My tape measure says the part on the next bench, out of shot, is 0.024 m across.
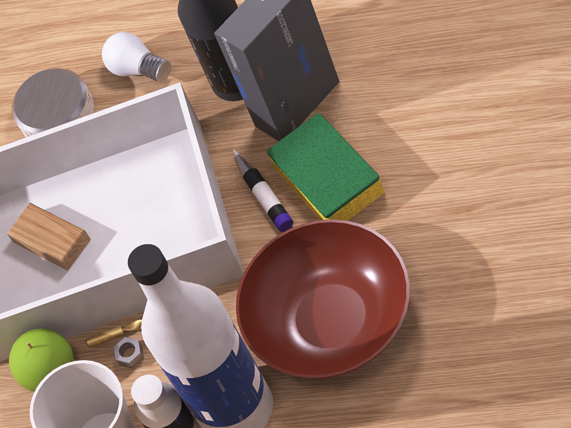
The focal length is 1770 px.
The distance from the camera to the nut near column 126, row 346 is 1.77 m.
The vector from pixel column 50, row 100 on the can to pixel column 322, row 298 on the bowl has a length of 0.39 m.
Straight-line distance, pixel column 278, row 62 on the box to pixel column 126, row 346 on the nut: 0.32 m.
